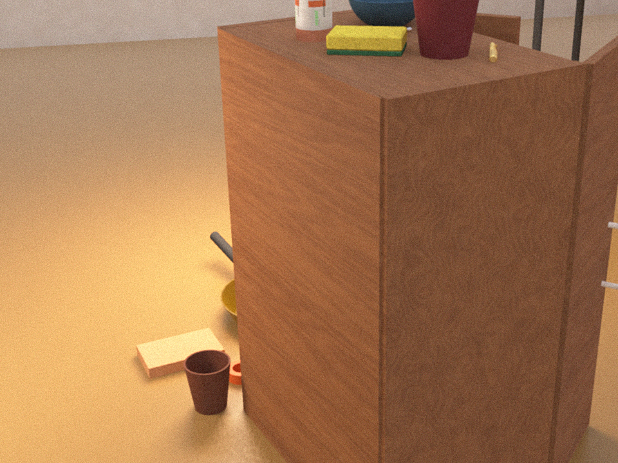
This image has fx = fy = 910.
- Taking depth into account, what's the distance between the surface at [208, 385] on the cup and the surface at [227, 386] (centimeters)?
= 4.2
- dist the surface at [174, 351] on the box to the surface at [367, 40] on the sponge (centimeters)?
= 79.2
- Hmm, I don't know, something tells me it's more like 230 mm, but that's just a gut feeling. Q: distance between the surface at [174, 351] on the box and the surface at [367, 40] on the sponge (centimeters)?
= 79.2
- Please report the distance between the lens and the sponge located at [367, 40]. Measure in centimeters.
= 108.2
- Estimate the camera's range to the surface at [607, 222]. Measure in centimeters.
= 126.8
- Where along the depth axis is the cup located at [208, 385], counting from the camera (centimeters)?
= 147.7
